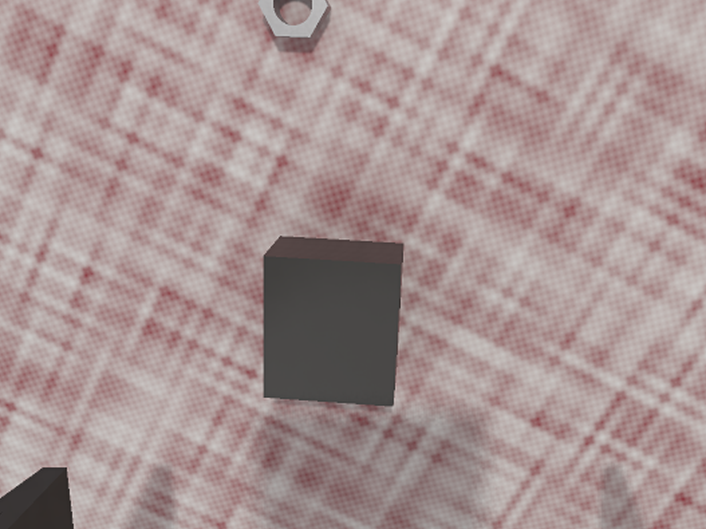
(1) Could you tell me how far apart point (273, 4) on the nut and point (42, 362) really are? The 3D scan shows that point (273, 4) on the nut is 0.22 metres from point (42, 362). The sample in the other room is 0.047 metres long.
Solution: 0.22 metres.
